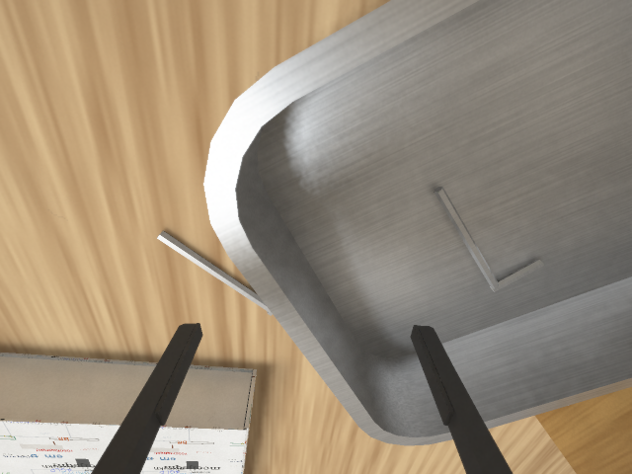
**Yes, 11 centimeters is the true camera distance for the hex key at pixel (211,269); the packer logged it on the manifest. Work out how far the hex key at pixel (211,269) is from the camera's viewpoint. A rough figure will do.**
11 centimeters

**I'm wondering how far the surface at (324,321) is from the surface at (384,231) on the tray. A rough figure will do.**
~4 centimeters

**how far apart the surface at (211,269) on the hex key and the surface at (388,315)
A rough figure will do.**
~8 centimeters

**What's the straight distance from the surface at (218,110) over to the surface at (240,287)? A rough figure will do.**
~7 centimeters

